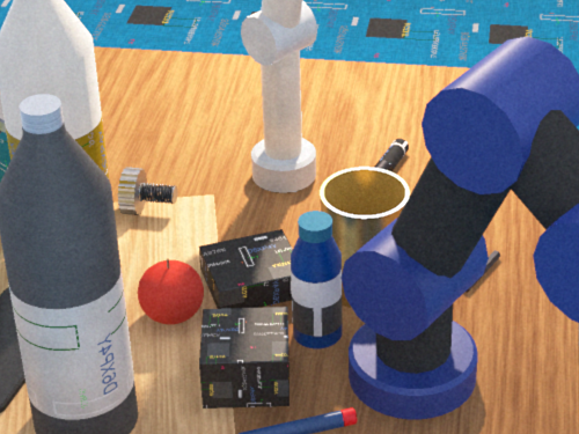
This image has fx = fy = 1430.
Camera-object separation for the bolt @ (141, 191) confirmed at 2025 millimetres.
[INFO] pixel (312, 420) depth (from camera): 1672 millimetres.
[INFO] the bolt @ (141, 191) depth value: 2025 millimetres.
